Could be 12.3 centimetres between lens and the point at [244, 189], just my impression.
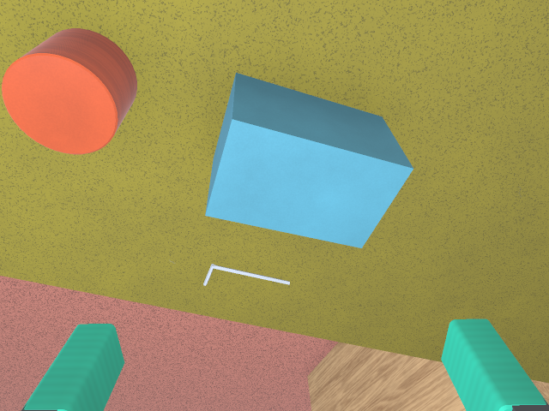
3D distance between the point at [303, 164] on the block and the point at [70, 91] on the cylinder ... 11.8 centimetres
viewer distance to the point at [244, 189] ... 20.2 centimetres
